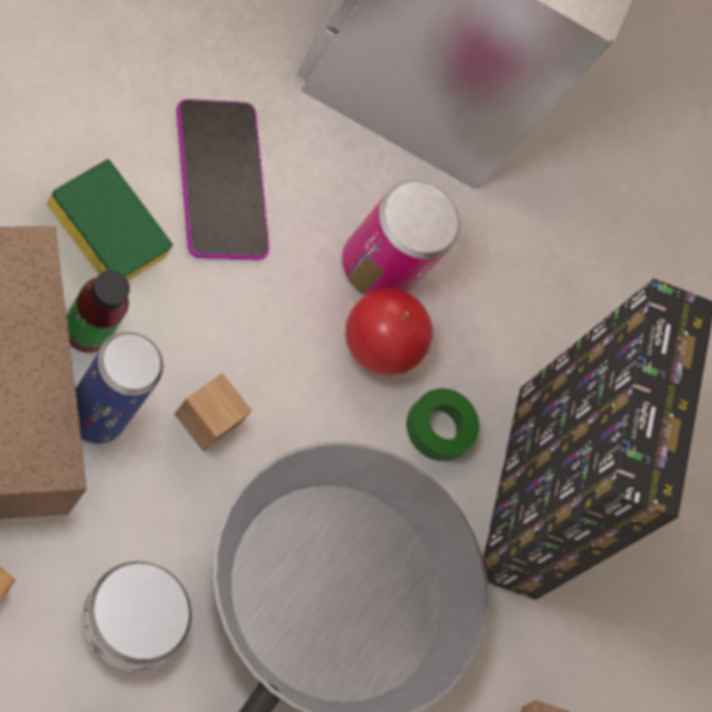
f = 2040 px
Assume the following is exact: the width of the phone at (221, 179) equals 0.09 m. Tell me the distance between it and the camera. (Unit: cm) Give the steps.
True size ≈ 9.0 cm (as stated)
Edge pixels: (183, 182), (262, 175)
Apparent size = √((262 − 183)² + (182 − 175)²) = 79 px
Depth = focal length × true size / apparent size = 2040 × 9.0 / 79 = 232.4 cm
